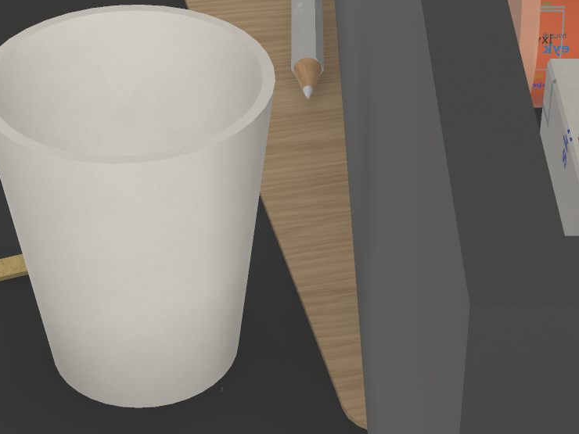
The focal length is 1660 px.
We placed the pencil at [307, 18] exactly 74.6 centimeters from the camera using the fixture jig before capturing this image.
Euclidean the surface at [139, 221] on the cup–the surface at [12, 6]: 30.7 centimeters
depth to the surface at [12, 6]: 78.5 centimeters
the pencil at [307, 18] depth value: 74.6 centimeters
